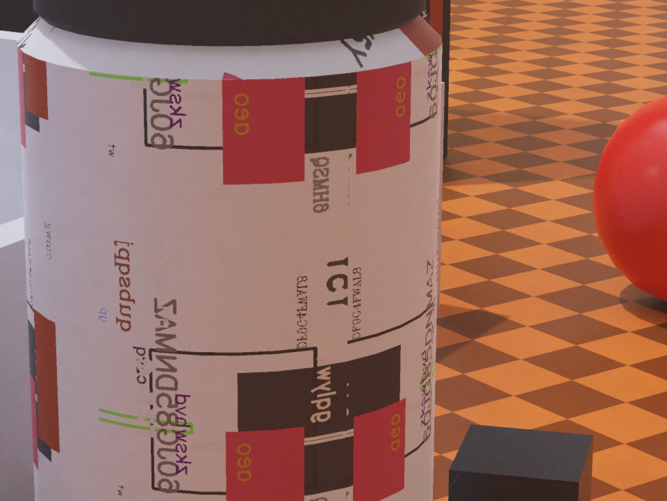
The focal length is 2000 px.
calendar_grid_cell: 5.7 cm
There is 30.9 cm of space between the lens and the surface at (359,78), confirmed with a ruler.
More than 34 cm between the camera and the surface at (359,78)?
Nope
